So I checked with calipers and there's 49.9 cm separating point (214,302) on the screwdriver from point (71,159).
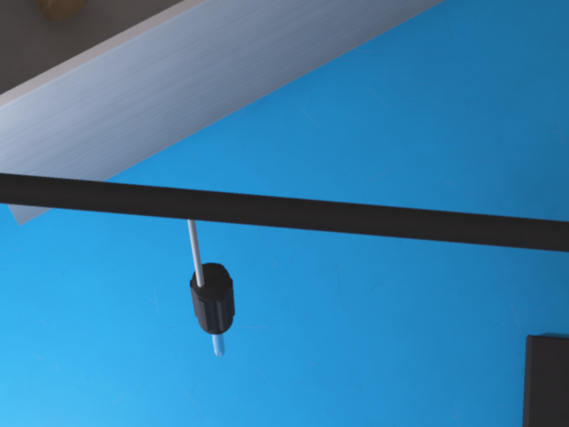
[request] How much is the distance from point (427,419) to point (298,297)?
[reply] 14.3 cm
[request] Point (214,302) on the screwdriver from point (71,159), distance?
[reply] 49.9 cm
